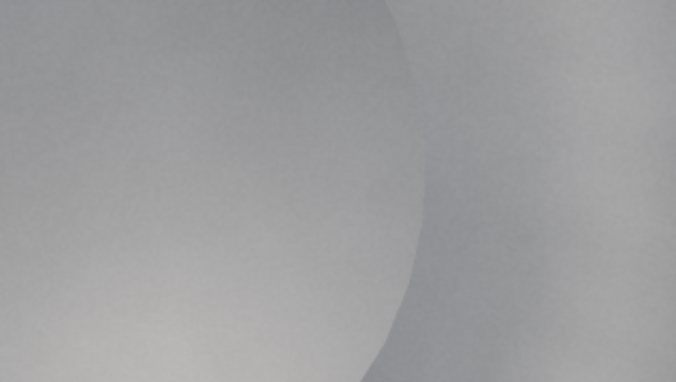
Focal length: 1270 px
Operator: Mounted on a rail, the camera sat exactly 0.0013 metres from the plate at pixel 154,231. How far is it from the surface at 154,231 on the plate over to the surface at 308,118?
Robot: Approx. 0.028 metres.
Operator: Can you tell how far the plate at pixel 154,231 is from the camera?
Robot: It looks closer to 0.183 metres, so I'd double-check that 0.0013 metres.
